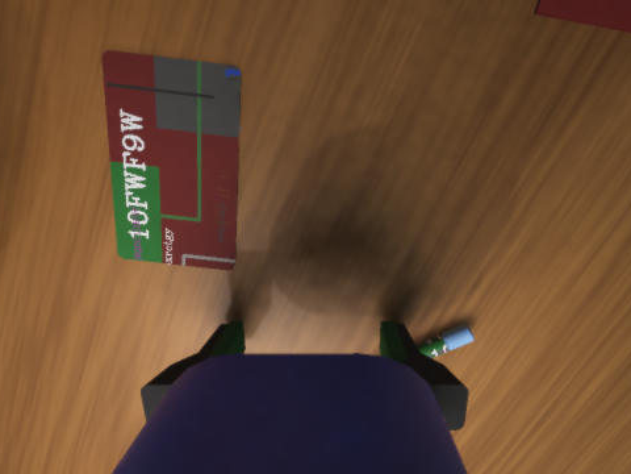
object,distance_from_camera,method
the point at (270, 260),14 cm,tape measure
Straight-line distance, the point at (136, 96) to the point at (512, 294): 17.4 cm.
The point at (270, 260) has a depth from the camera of 14 cm.
